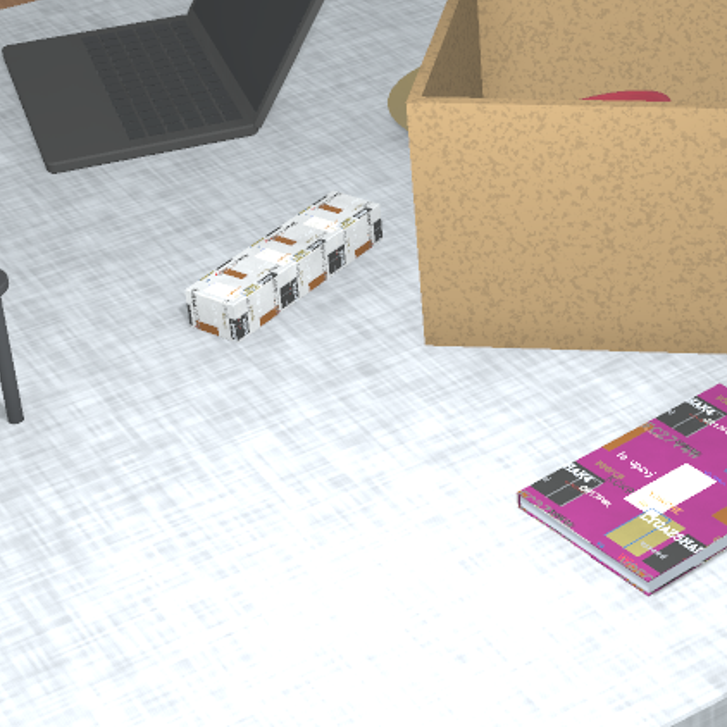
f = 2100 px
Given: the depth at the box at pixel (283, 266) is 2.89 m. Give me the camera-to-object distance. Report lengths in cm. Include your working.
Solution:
Depth: about 289.0 cm (given)
So the depth is 289.0 cm.
